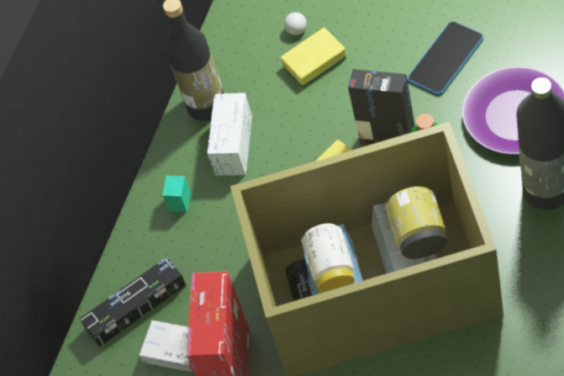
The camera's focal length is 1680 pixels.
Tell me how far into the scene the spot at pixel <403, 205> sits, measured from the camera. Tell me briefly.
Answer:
The depth of the spot at pixel <403, 205> is 2.8 m.
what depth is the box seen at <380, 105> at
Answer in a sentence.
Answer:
The range from the camera to the box seen at <380, 105> is 2.94 m.
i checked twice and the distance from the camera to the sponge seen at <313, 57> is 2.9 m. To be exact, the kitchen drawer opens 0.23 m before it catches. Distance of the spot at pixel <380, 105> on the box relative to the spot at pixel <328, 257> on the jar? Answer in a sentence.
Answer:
The distance from the spot at pixel <328, 257> on the jar to the spot at pixel <380, 105> on the box is 0.32 m.
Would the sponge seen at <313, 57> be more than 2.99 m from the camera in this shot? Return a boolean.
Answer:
false
